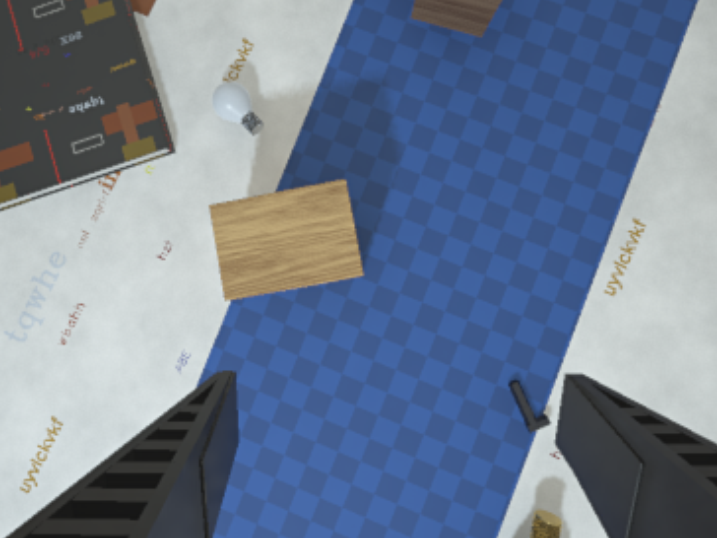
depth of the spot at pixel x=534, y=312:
34 cm
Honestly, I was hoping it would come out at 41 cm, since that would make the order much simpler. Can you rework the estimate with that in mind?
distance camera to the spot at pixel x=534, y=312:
34 cm
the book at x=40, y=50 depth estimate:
32 cm
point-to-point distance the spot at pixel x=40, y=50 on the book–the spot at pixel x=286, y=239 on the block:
24 cm
